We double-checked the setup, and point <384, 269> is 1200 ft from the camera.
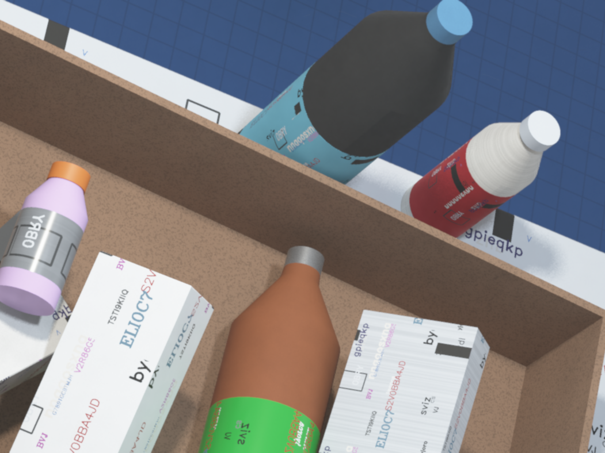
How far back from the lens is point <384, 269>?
About 7.5 ft, going by the photo. Is 1200 ft a typo?
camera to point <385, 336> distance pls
approximately 7.1 ft
